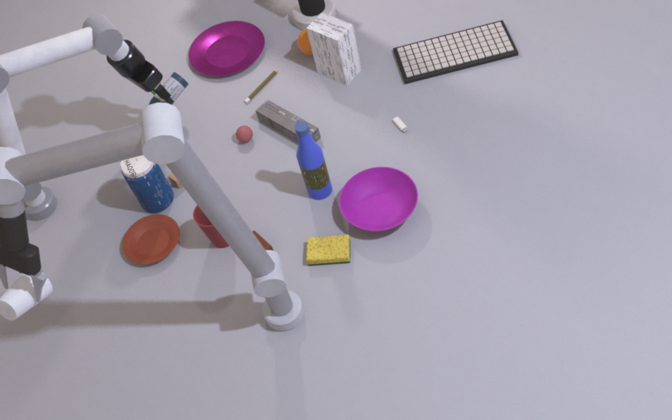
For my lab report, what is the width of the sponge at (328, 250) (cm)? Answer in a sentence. It's about 7 cm across.
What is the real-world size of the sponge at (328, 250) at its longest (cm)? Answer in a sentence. That's around 10 cm.
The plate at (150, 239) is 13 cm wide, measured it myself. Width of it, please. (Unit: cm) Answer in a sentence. It's 13 cm, as stated.
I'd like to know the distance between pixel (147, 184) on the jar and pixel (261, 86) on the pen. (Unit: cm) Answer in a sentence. It comes to 43 cm.
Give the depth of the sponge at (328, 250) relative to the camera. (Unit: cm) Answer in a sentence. The camera is 171 cm from the sponge at (328, 250).
